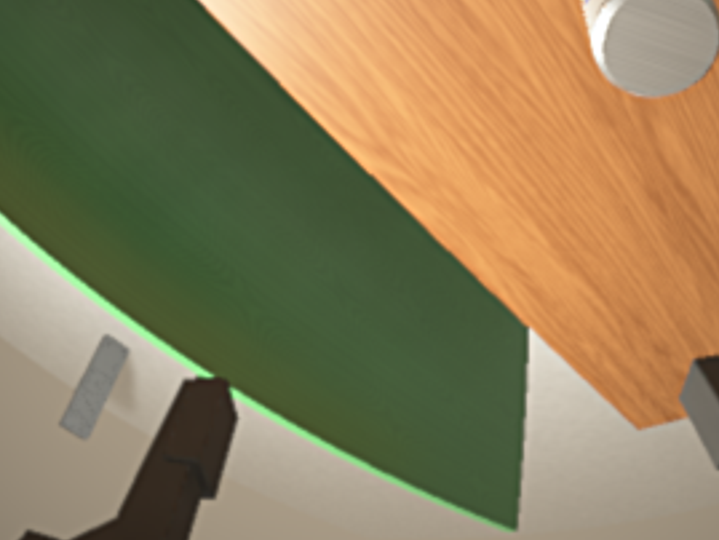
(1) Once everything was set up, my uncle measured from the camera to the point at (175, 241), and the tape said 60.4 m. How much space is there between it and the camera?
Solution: I think there's been a mix-up: it looks like 60.4 cm, not 60.4 m.
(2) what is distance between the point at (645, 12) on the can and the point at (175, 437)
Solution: about 27.1 cm
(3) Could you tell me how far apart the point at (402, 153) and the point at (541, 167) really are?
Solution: about 12.3 cm
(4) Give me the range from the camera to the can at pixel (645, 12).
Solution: about 23.4 cm
